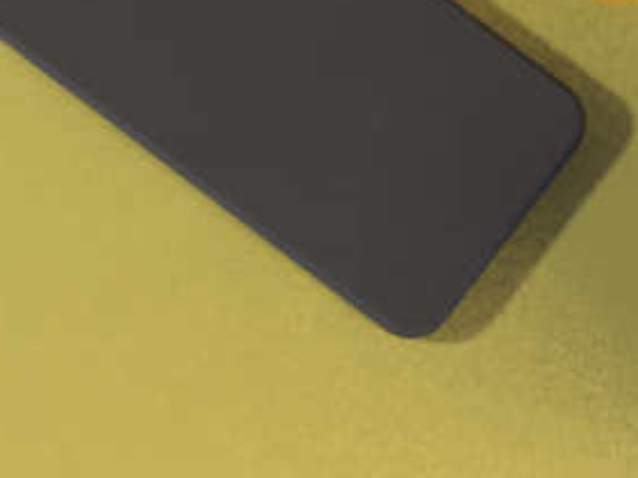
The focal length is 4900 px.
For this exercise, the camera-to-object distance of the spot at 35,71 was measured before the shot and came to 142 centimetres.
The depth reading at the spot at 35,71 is 142 centimetres.
